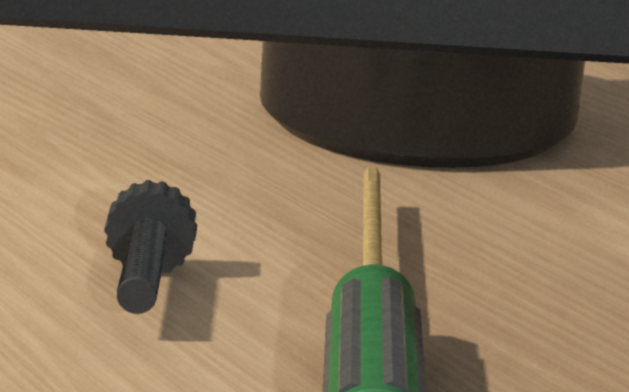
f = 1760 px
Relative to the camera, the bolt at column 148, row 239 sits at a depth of 35.4 centimetres.
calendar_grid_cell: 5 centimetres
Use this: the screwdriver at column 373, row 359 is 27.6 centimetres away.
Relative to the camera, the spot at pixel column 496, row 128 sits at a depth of 40.4 centimetres.
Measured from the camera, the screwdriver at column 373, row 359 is 27.6 centimetres away.
